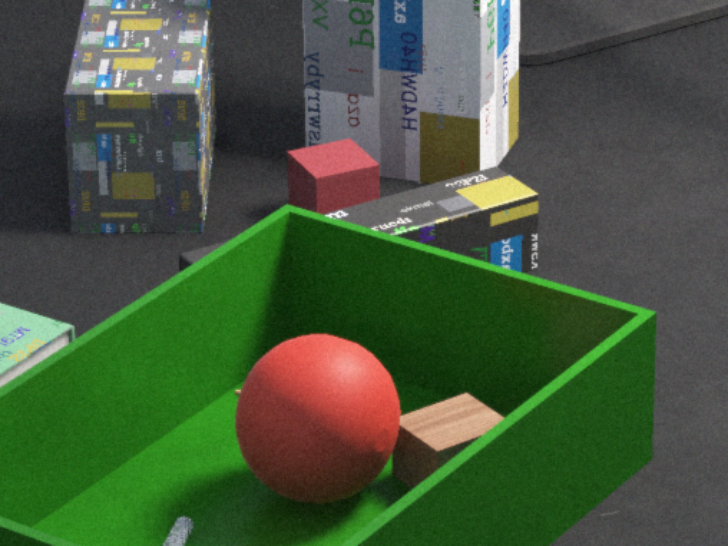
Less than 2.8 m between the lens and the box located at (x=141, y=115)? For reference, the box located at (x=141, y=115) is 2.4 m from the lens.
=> Yes
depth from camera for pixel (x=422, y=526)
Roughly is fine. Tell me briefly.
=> Depth: 1.9 m.
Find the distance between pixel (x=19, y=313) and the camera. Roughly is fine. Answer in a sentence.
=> The depth is 2.3 m.
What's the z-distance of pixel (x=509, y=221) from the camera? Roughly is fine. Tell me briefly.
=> 2.4 m.
